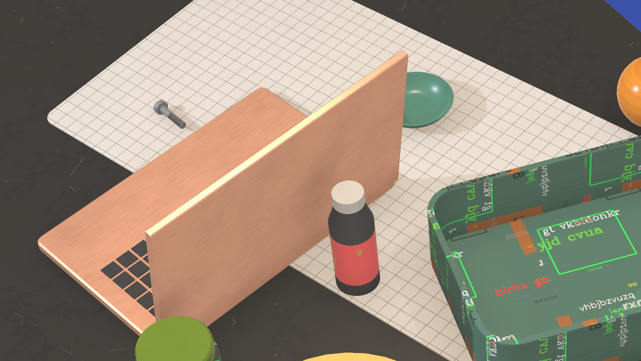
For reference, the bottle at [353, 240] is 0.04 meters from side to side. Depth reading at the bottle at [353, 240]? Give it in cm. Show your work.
Actual size = 4.0 cm (given)
Edge pixels: (330, 240), (375, 235)
Size in pixels = sqrt((375 - 330)^2 + (240 - 235)^2) = 45 px
Focal length ≈ 1660 px
Depth = focal length * actual size / size in pixels = 1660 * 4.0 / 45 = 147.6 cm
